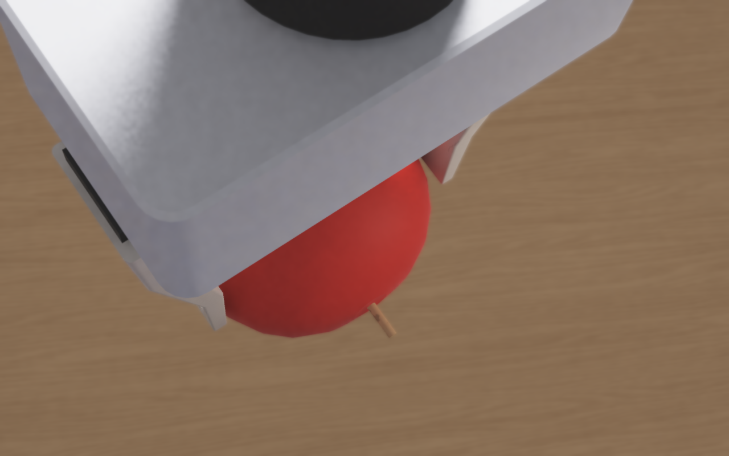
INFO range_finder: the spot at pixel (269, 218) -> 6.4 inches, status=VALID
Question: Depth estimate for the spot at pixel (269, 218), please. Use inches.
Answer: 6.4 inches.

